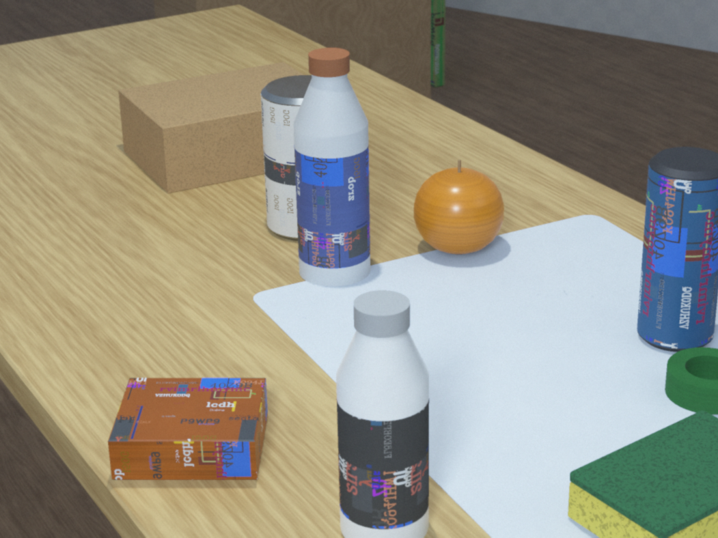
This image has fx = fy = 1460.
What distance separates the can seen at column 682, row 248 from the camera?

about 38.1 inches

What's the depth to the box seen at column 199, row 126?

about 50 inches

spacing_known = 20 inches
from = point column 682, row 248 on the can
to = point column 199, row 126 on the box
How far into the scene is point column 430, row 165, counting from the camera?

about 55.7 inches

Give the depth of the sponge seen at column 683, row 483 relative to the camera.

about 33.8 inches

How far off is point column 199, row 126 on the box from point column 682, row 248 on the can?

20 inches

